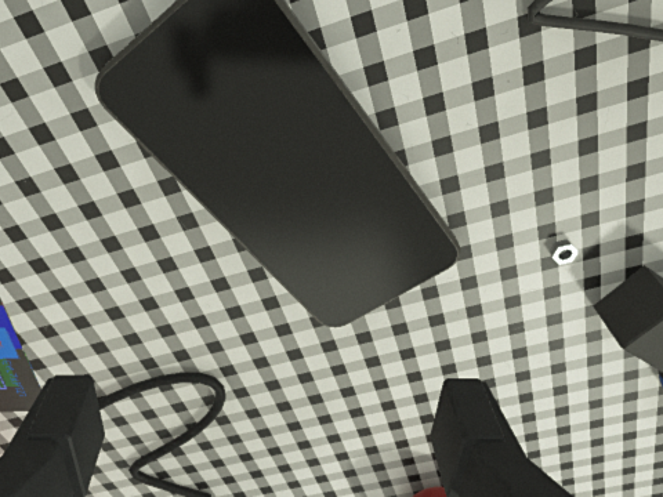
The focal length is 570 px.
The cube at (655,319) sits 26 cm from the camera.
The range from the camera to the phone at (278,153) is 22 cm.
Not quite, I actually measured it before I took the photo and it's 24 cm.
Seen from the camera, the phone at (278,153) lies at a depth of 24 cm.
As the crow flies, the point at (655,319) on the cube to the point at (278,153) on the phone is 20 cm.
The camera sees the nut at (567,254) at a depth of 29 cm.
